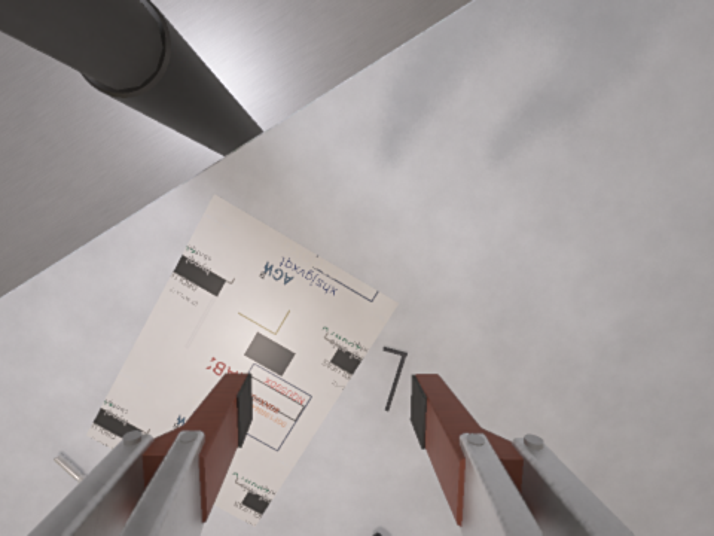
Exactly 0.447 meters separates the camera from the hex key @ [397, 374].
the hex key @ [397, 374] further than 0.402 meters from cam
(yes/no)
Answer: yes
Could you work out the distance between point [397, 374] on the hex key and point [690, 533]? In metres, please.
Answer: 0.439 meters
